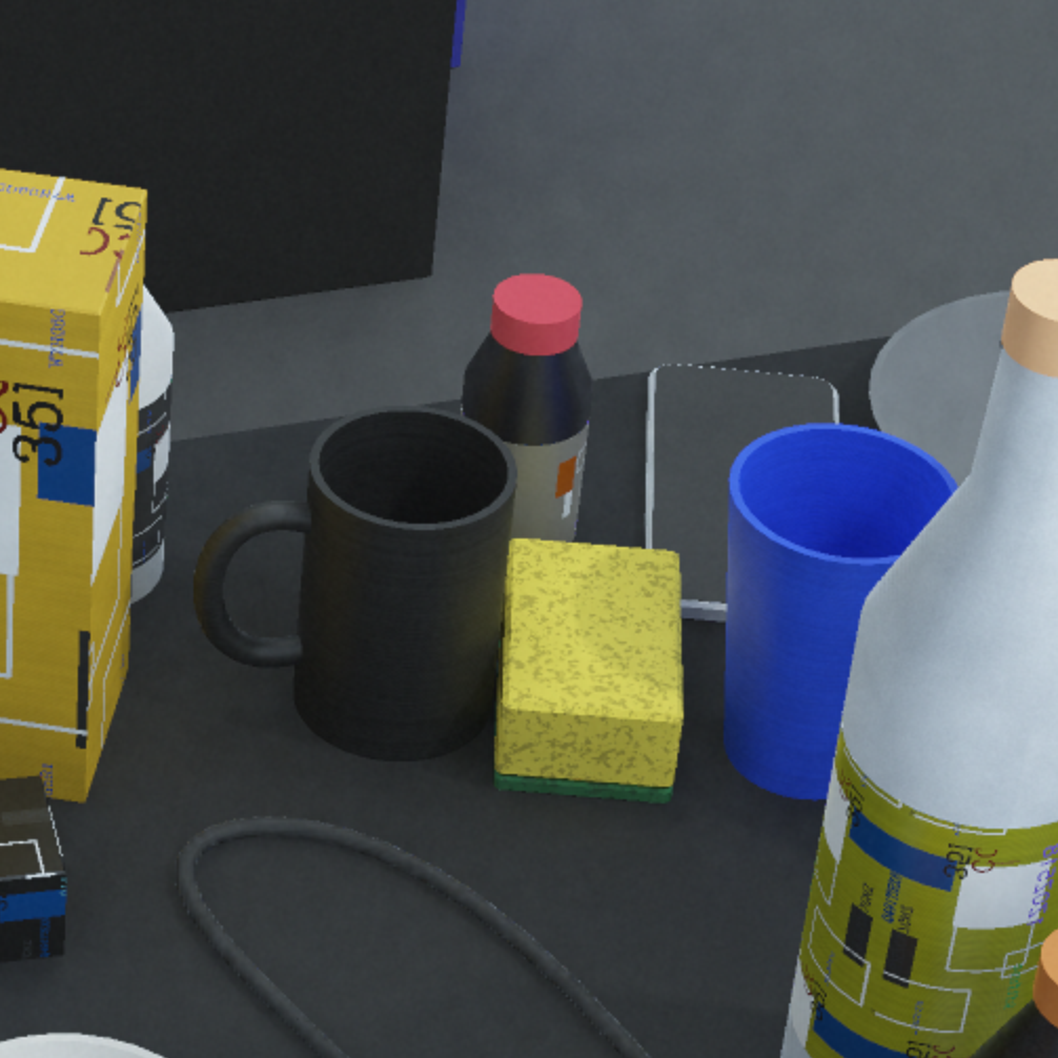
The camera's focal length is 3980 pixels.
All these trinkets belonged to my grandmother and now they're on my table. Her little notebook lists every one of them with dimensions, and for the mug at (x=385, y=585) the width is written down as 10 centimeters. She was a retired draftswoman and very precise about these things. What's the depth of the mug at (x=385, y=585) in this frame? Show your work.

True span ~ 10.0 cm (your figure)
Edge pixels: (198, 560), (503, 594)
Span in the image = sqrt((503 - 198)**2 + (594 - 560)**2) = 307 px
Depth = focal length * true span / span in the image = 3980 * 10.0 / 307 = 129.6 cm
